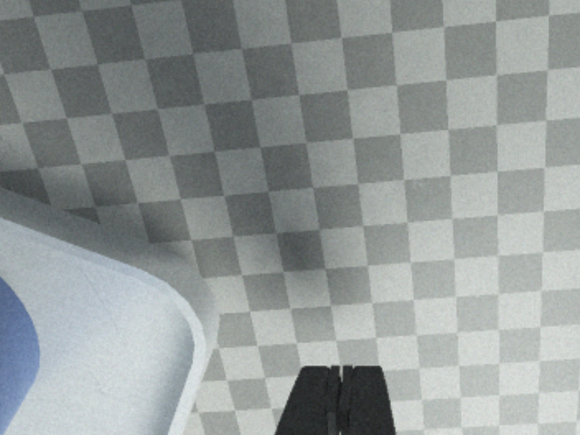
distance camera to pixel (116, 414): 17.6 centimetres
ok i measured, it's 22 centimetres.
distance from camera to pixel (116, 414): 22 centimetres
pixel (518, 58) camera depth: 15.7 centimetres
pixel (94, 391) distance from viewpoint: 21.7 centimetres
